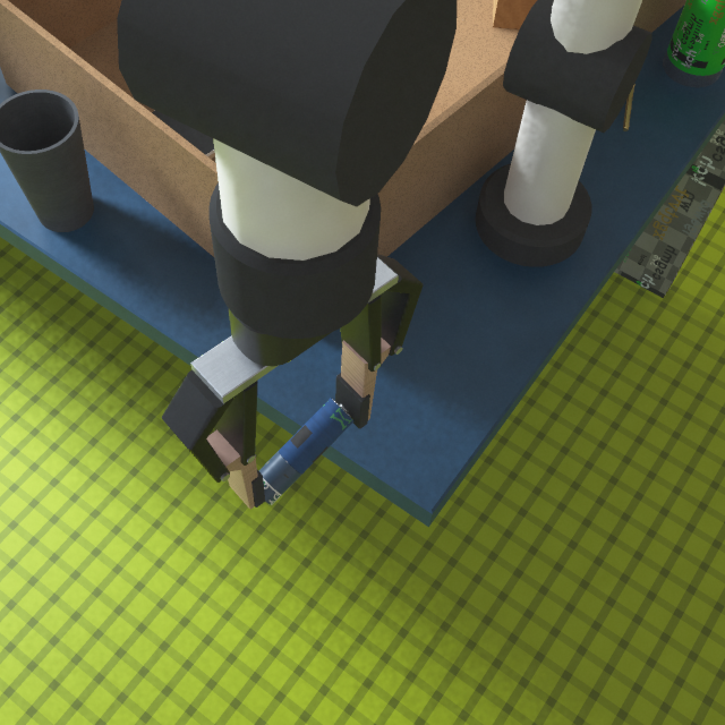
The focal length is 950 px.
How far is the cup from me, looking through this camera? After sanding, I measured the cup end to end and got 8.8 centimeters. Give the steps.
Real size = 8.8 cm (given)
Edges: (17, 94), (89, 218)
Apparent size = sqrt((89 - 17)**2 + (218 - 94)**2) = 143 px
Depth = focal length * real size / apparent size = 950 * 8.8 / 143 = 58.5 cm
